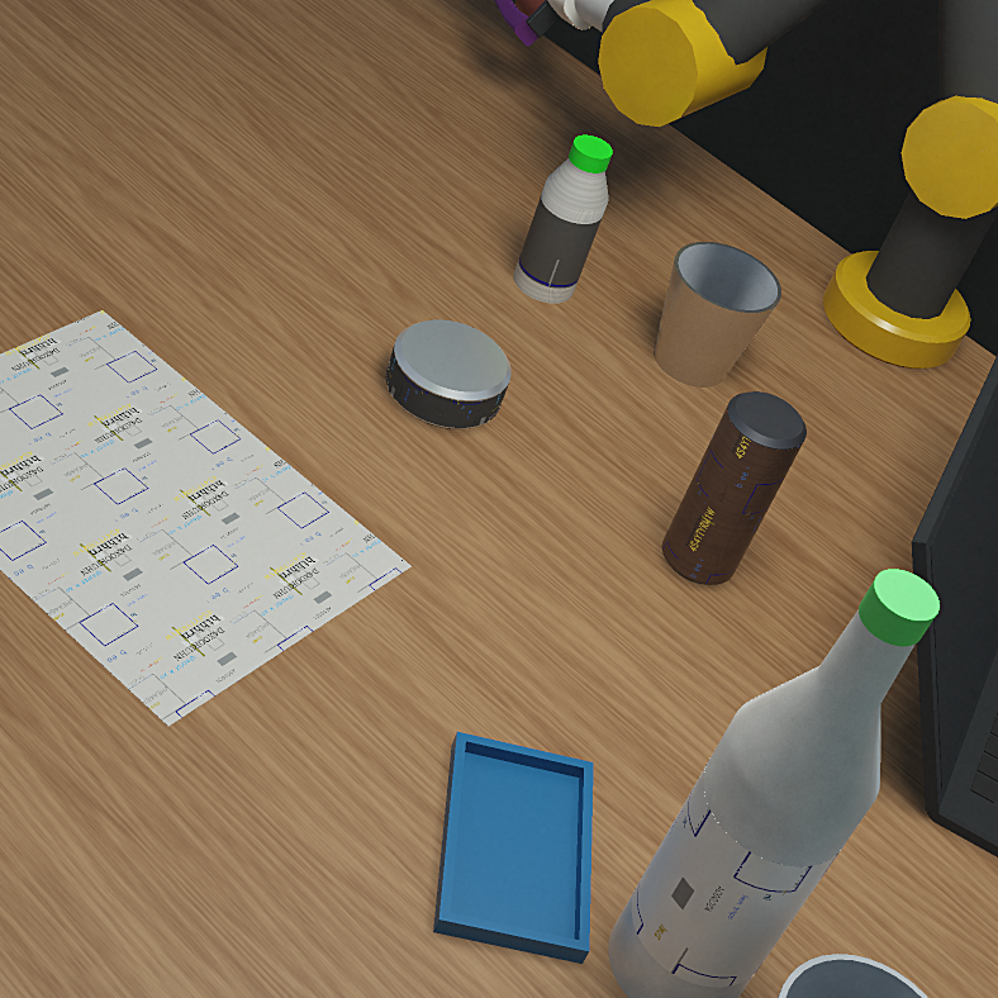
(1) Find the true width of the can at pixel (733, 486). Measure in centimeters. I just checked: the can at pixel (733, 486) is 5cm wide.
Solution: 5 centimetres
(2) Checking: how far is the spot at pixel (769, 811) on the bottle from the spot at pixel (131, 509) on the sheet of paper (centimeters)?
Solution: Roughly 45.5 centimetres
